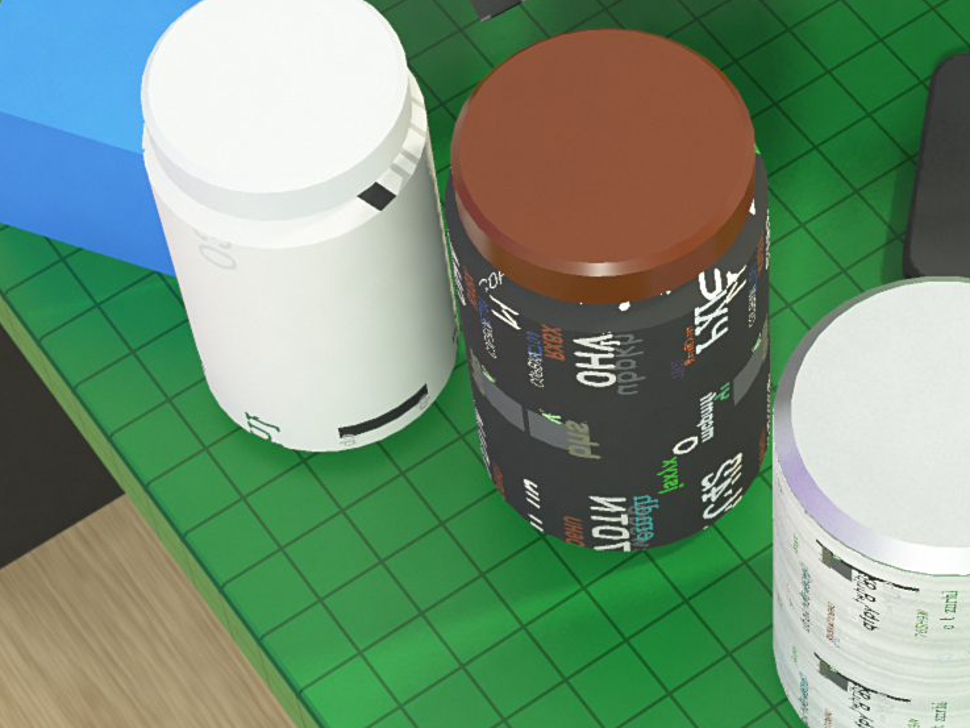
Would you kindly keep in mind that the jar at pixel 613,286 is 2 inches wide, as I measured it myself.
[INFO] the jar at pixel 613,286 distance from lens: 20 inches
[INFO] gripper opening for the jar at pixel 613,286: 2 inches
